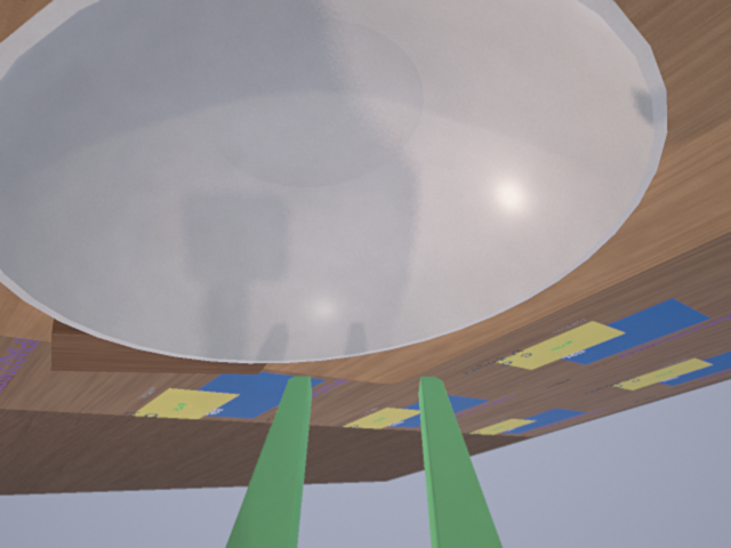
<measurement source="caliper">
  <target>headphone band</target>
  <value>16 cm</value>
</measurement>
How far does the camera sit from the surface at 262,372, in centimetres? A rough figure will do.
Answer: 41
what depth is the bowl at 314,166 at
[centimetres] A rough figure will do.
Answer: 20
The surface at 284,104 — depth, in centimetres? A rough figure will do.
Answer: 17
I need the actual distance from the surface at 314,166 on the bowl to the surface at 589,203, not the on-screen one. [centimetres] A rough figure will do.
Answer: 10
